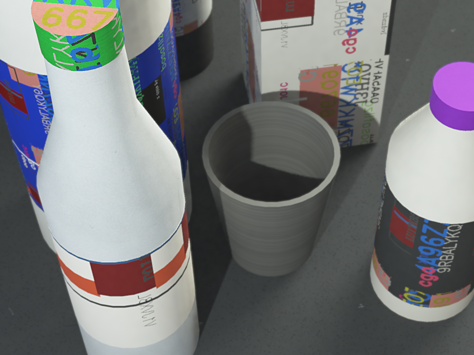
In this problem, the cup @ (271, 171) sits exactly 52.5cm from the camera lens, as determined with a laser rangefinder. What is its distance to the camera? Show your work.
Distance from the camera ≈ 52.5 cm (from the question)
So the depth is 52.5 cm.
